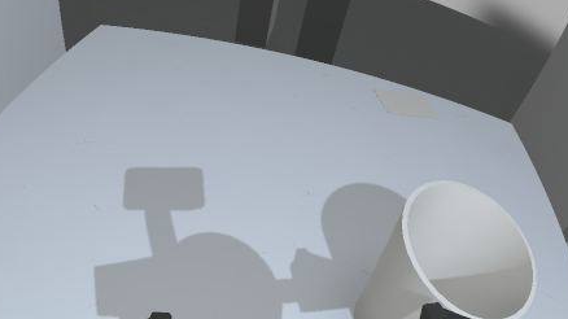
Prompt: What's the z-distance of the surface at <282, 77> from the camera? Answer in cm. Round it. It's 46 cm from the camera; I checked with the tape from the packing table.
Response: 46

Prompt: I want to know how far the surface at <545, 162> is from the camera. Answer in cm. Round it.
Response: 138

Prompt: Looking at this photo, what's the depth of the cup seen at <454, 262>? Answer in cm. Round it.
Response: 23

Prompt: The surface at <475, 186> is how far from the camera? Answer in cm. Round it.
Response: 38

